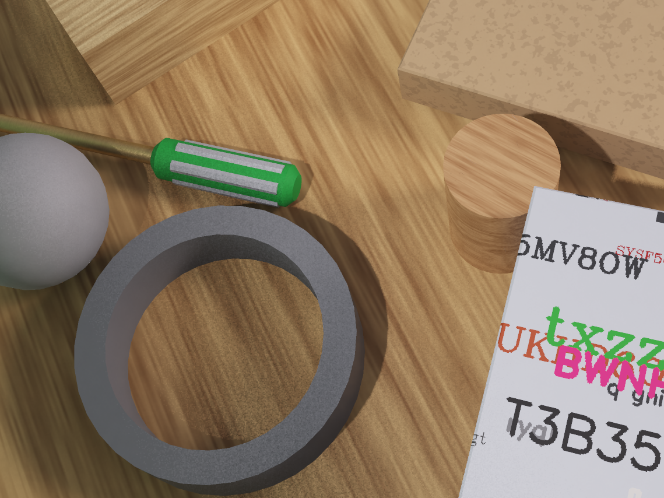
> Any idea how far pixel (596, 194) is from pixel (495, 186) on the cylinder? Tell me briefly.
About 65 millimetres, straight-line.
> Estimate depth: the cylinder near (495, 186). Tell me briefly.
328 millimetres, roughly.
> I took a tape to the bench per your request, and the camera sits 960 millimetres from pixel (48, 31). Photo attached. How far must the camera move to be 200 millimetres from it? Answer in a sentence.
Going by the figure you gave, it's 760 millimetres.
